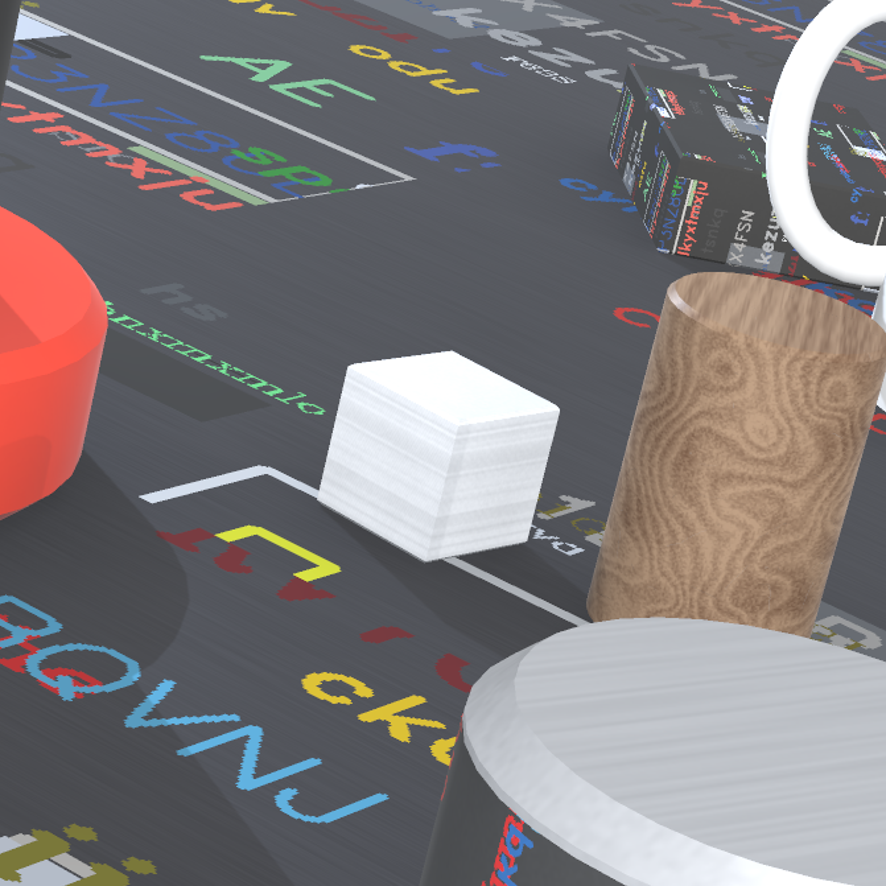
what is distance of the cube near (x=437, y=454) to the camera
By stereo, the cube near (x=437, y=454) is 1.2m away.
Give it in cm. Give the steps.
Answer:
Distance from the camera ≈ 120.0 cm (your figure)
Answer: 120.0 cm
